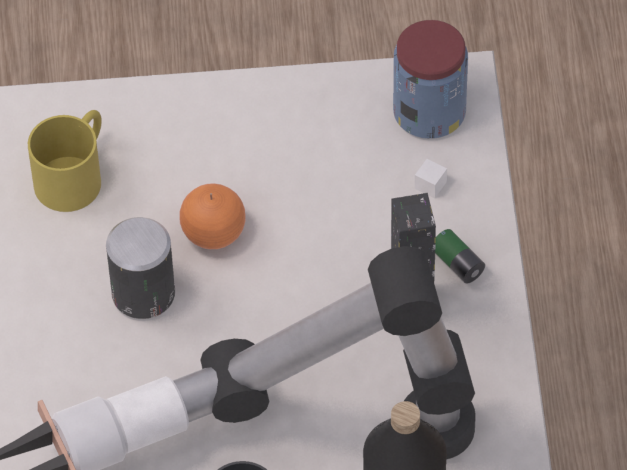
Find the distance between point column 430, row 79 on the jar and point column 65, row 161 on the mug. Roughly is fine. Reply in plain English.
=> Point column 430, row 79 on the jar and point column 65, row 161 on the mug are 0.5 meters apart.
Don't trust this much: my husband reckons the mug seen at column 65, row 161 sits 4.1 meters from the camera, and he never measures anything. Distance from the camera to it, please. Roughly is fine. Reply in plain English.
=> The mug seen at column 65, row 161 has a depth from the camera of 4 meters.
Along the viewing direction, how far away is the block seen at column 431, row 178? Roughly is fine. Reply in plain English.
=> The range from the camera to the block seen at column 431, row 178 is 3.9 meters.
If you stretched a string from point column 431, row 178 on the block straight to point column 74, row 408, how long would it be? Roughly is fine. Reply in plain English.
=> The segment joining point column 431, row 178 on the block and point column 74, row 408 has a length of 0.5 meters.
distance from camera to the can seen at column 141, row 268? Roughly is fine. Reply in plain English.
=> The distance between the lens and the can seen at column 141, row 268 is 3.8 meters.
